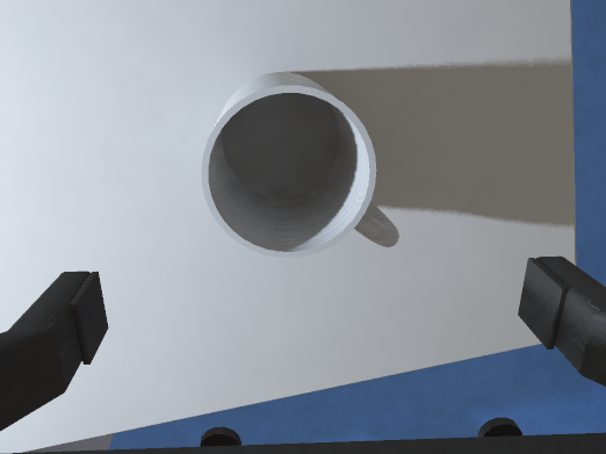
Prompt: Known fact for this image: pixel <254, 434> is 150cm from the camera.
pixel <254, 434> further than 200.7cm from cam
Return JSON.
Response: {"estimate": false}

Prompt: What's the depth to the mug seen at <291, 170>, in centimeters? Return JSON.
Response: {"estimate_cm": 33.2}

